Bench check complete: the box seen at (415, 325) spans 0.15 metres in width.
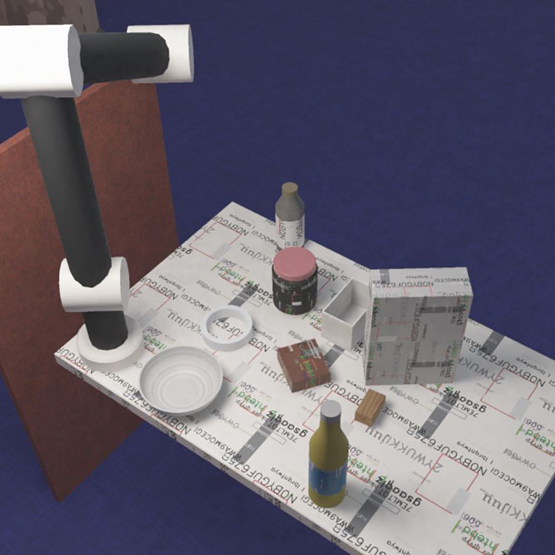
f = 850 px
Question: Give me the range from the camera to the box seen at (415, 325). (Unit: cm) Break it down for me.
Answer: True span: about 15.0 cm, as given
Edges: (365, 327), (466, 325)
Apparent span = sqrt((466 - 365)^2 + (327 - 325)^2) = 101 px
Depth = focal length * true span / apparent span = 850 * 15.0 / 101 = 126.2 cm
